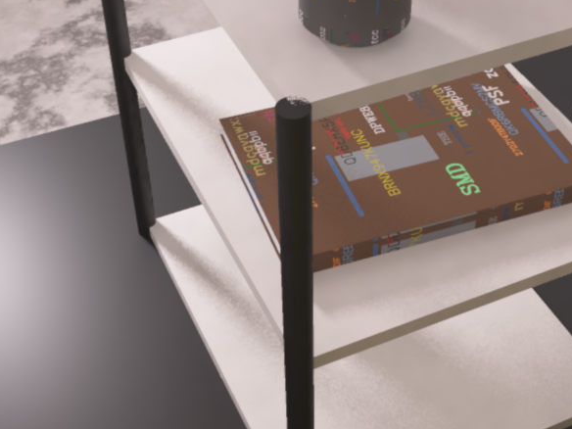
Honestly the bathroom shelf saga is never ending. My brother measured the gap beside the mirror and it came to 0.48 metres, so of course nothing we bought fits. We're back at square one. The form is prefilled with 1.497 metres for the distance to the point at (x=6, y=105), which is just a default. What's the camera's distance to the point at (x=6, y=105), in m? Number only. 2.76
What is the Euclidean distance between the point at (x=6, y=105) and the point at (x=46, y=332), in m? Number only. 1.855
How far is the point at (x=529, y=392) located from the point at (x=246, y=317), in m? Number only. 0.266
